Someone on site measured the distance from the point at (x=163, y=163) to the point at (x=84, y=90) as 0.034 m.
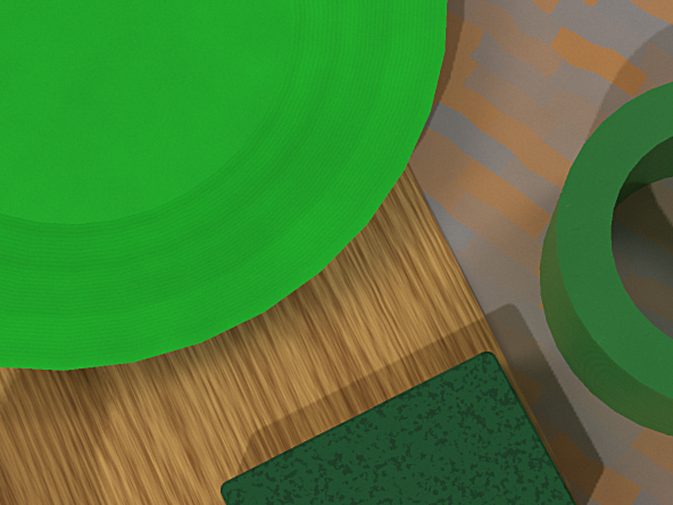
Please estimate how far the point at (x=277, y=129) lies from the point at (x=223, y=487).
0.112 m

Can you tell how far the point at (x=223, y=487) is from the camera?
0.416 m

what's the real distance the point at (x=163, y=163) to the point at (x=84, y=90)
0.034 m

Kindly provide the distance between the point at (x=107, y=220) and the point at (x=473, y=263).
0.109 m

